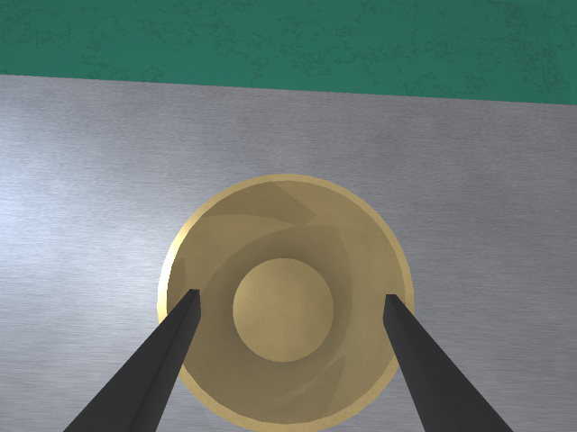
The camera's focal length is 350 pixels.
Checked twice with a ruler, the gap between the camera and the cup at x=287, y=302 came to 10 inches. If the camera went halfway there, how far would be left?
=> 5 inches
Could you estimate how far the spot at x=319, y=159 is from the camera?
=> About 11.9 inches
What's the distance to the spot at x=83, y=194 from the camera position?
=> About 11.2 inches
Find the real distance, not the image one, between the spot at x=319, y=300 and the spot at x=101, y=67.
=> About 76.7 inches
